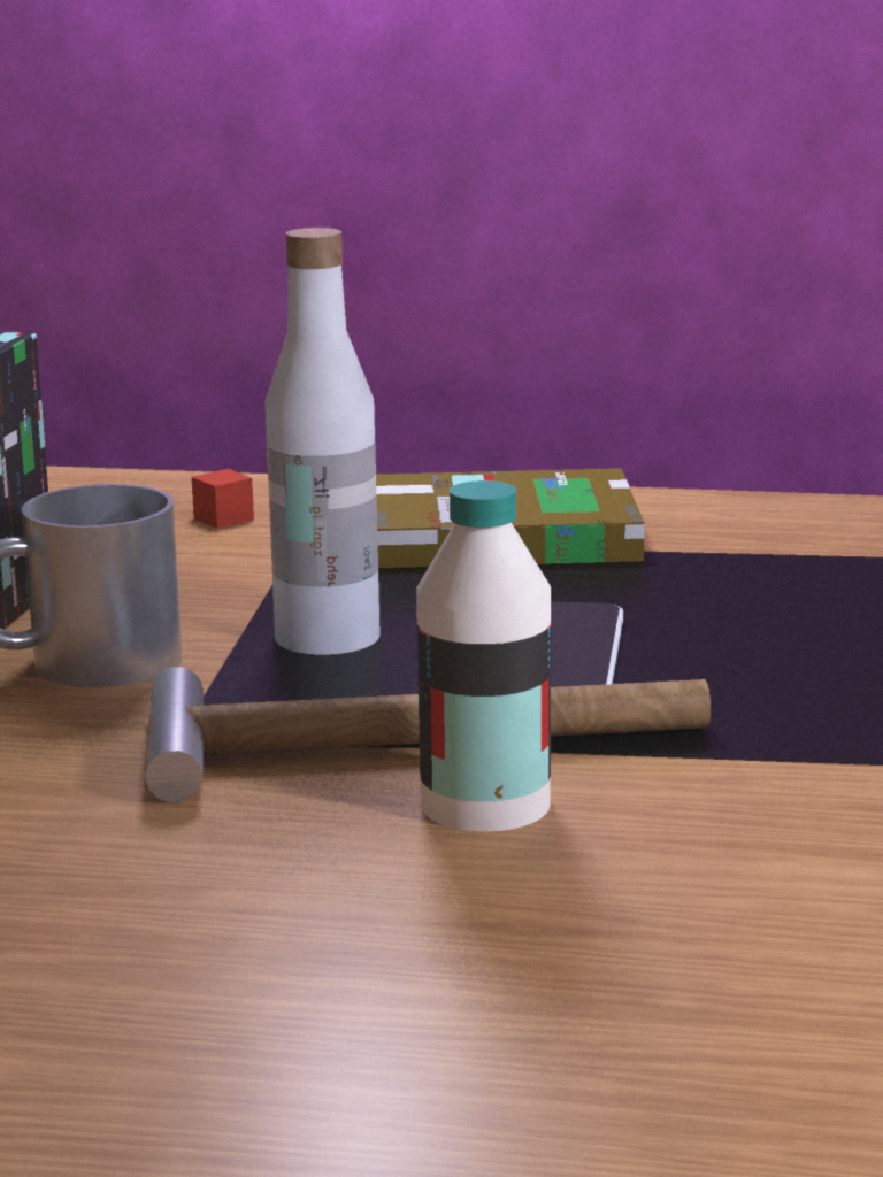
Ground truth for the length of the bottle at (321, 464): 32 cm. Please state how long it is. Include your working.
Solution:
Physical span = 32.0 cm (as stated)
Answer: 32.0 cm
